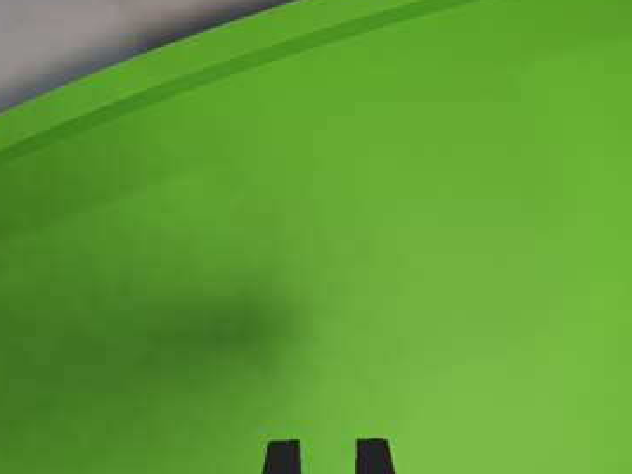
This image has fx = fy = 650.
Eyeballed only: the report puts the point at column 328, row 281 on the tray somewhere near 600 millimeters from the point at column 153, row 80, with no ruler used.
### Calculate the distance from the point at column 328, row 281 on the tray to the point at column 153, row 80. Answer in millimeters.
Approximately 57 millimeters.

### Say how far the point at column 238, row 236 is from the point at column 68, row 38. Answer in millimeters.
Approximately 61 millimeters.

